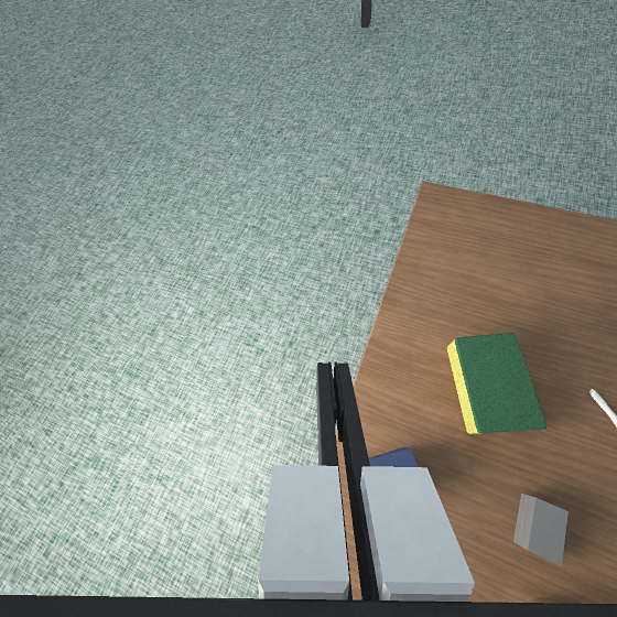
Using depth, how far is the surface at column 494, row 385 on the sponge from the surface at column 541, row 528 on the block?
13.5 centimeters
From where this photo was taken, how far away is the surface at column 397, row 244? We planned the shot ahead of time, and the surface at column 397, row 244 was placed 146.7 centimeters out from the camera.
146.7 centimeters
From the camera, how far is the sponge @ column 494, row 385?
35 centimeters
